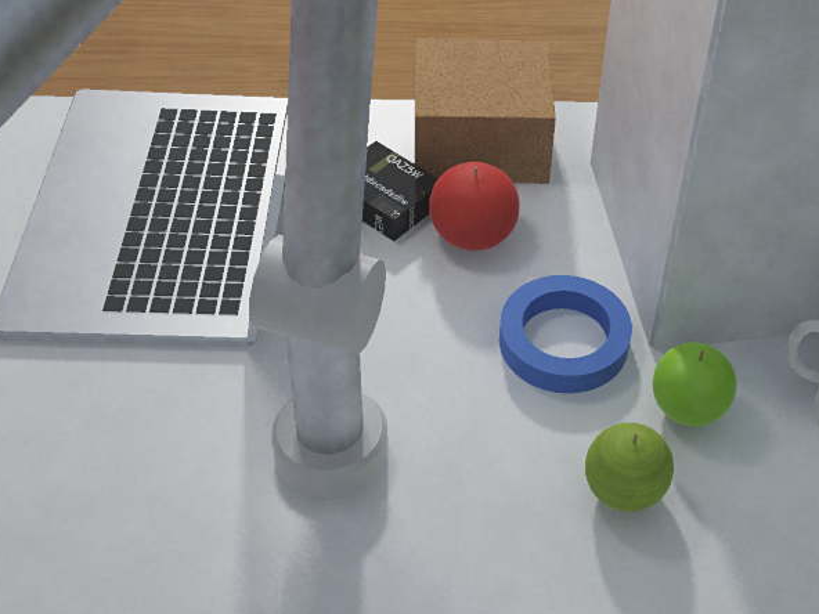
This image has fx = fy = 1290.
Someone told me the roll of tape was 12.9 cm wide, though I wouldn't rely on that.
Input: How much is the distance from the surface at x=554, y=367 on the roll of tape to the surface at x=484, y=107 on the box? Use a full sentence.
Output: Taking depth into account, the surface at x=554, y=367 on the roll of tape and the surface at x=484, y=107 on the box are 27.3 cm apart.
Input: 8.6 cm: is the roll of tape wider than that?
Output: yes
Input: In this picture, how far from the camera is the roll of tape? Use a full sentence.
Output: Measured from the camera, the roll of tape is 107 cm away.
